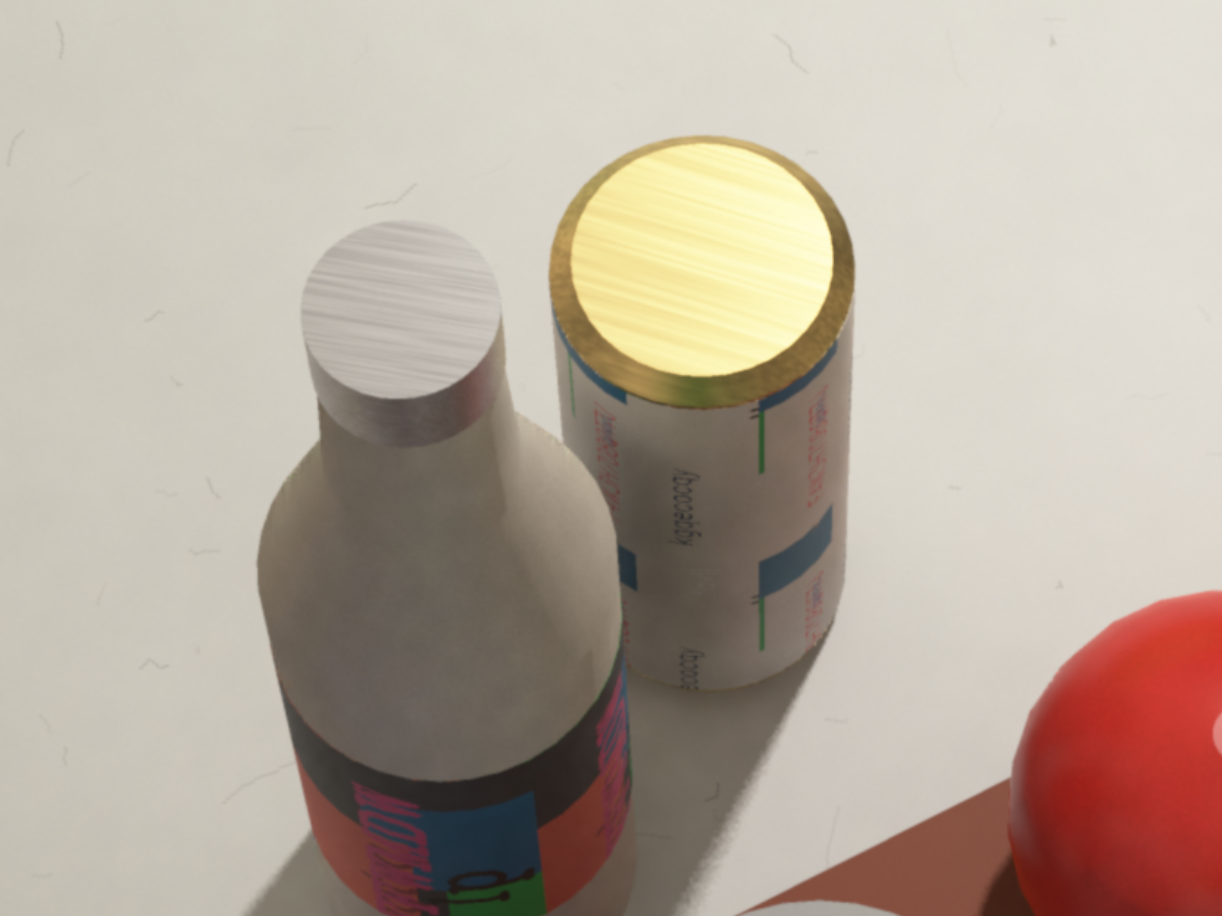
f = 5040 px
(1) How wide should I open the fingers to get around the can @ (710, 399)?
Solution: I'd estimate 5.2 centimetres.
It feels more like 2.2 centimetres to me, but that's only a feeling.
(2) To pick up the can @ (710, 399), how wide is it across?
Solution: My estimate is 5.2 centimetres.
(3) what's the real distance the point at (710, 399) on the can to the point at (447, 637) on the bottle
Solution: 7.5 centimetres
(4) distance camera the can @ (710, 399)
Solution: 85.8 centimetres or so.
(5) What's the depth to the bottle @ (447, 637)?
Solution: Roughly 80.9 centimetres.
